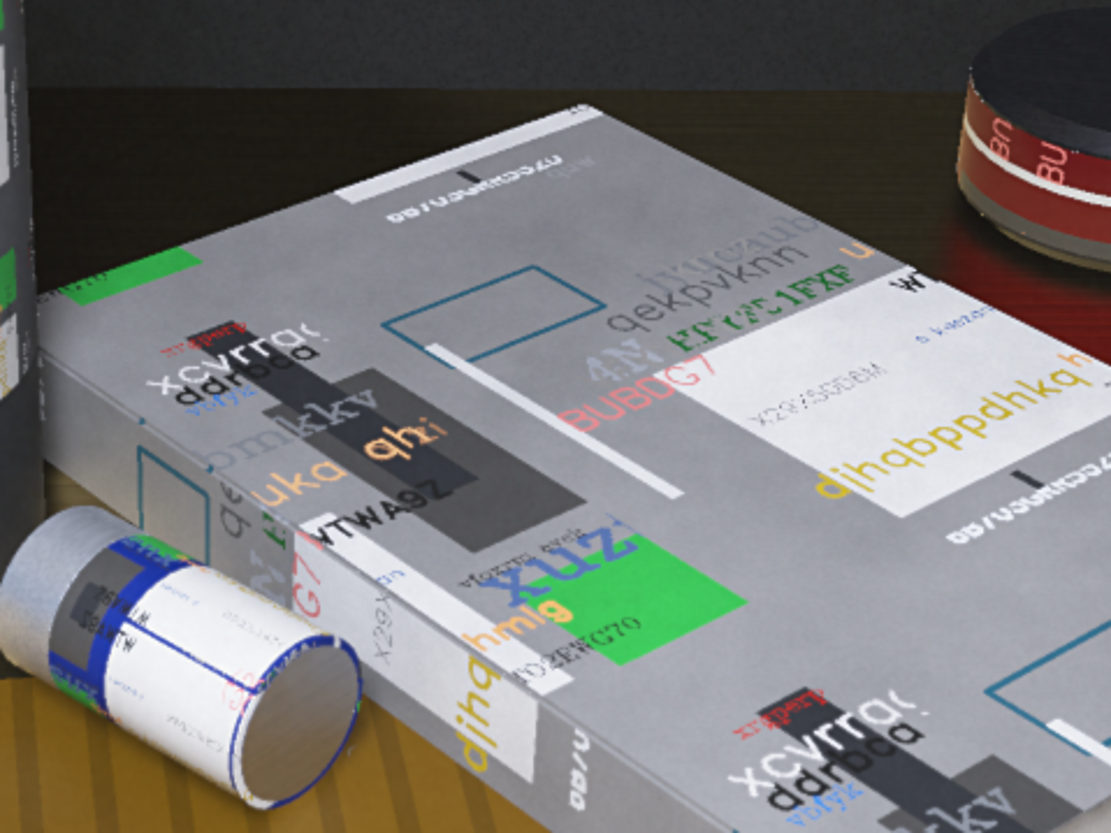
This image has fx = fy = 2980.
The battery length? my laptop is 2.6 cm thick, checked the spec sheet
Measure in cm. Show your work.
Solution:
Distance from the camera ≈ 53.2 cm
Edges: (12, 564), (342, 747)
Size in the image = sqrt((342 - 12)^2 + (747 - 564)^2) = 377 px
Physical size = distance from the camera * size in the image / focal length = 53.2 * 377 / 2980 = 6.7 cm
